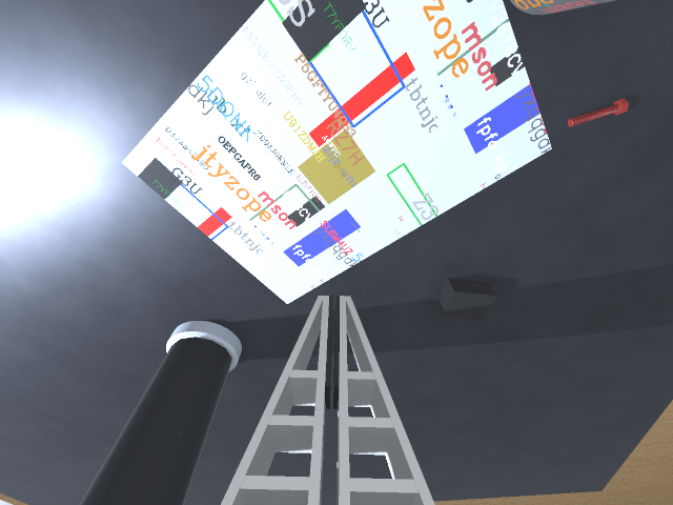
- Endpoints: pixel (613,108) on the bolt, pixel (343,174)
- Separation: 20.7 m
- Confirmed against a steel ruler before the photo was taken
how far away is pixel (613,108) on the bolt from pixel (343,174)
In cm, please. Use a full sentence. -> I think there's been a mix-up: it looks like 20.7 centimeters, not 20.7 m.
